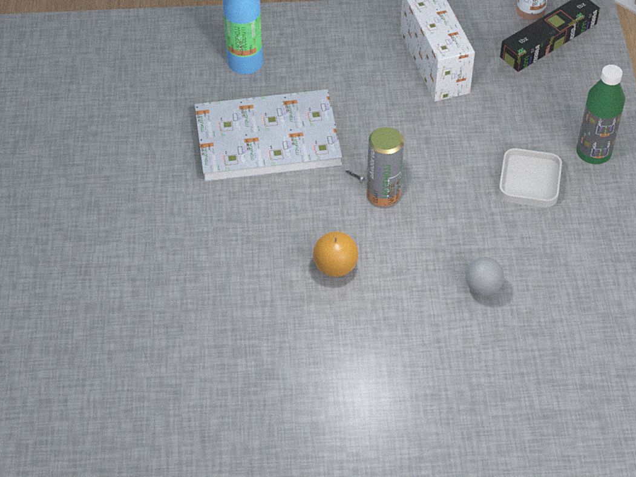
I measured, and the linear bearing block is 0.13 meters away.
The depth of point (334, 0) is 2.4 meters.
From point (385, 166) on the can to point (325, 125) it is 0.2 meters.
